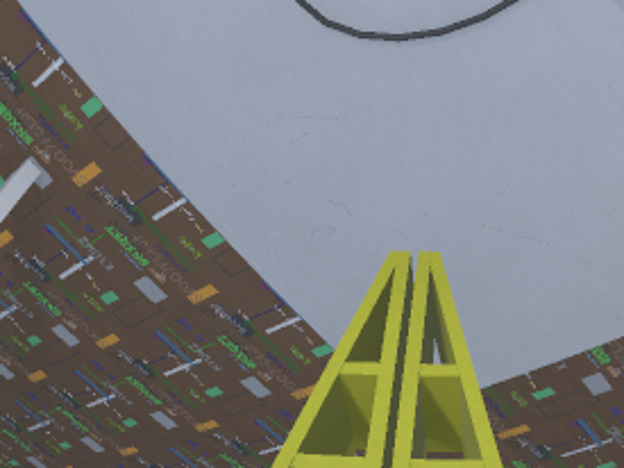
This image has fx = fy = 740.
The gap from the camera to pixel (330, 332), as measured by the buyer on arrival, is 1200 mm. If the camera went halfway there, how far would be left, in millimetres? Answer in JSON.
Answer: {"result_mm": 600}
